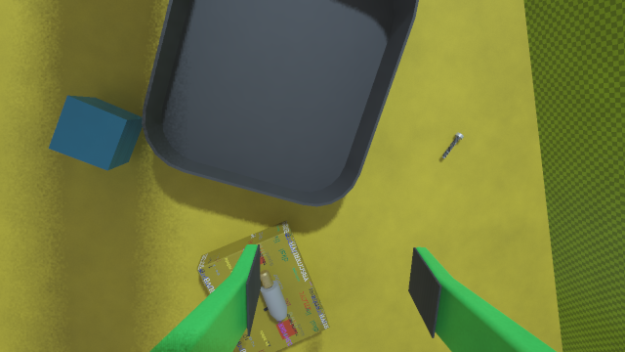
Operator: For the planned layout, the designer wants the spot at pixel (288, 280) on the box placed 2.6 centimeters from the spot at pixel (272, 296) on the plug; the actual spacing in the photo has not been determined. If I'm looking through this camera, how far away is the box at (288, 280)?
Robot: 28 centimeters.
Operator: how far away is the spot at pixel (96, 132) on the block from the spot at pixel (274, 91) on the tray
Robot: 13.3 centimeters.
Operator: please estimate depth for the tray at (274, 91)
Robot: 27 centimeters.
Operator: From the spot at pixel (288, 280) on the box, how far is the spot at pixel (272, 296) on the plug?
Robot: 2.1 centimeters.
